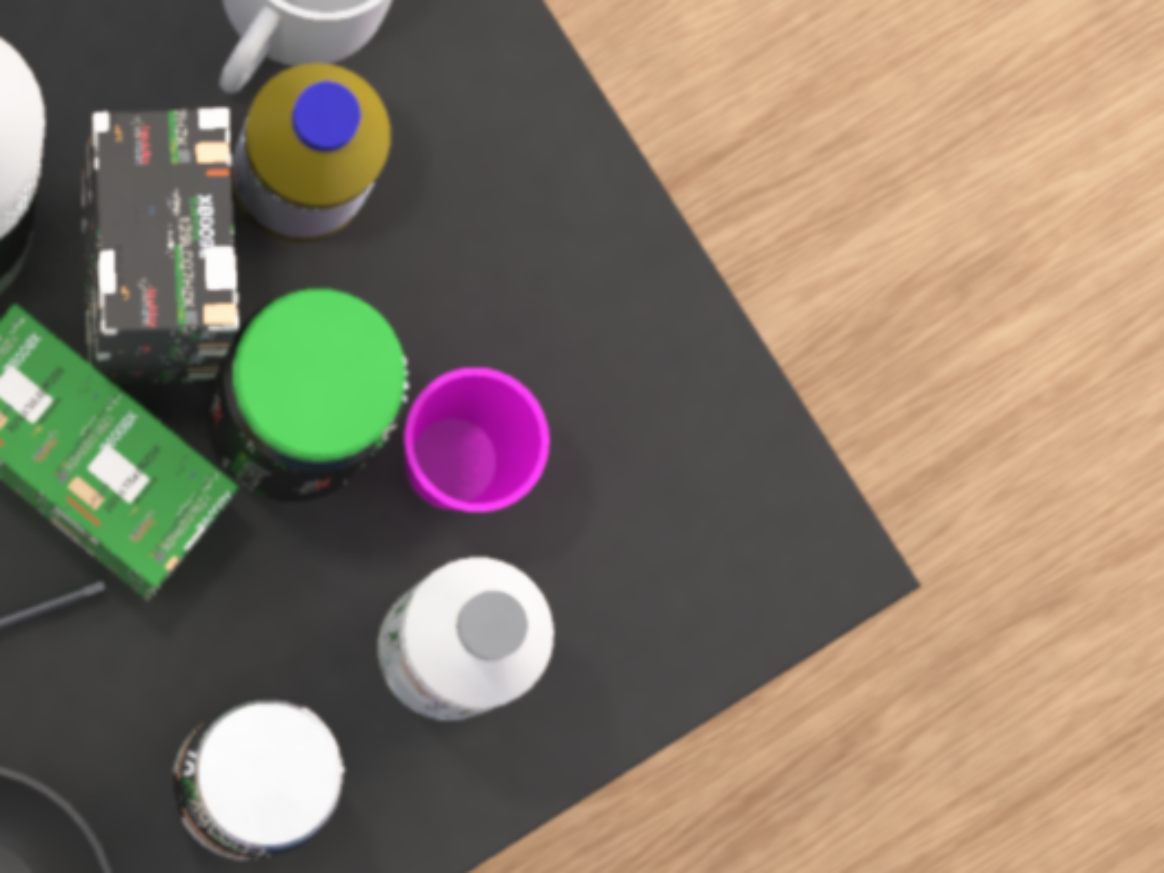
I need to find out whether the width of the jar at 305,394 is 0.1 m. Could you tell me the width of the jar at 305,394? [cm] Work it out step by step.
Depth ≈ 160.2 cm
Endpoints: (225, 356), (388, 437)
Span in pixels = √((388 − 225)² + (437 − 356)²) = 182 px
Focal length ≈ 3660 px
Real span = depth × span in pixels ÷ focal length = 160.2 × 182 ÷ 3660 = 8.0 cm
